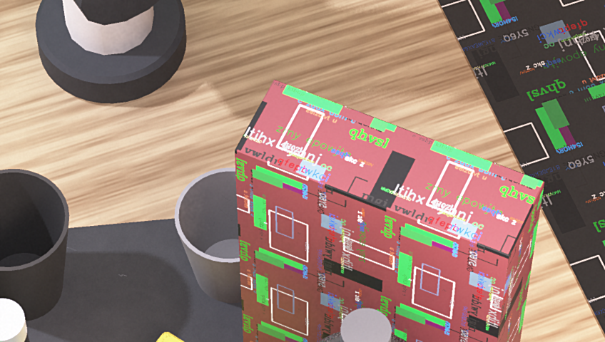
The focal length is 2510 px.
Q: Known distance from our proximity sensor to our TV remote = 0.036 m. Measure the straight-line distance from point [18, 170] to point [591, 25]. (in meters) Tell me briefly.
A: My estimate is 1.1 m.
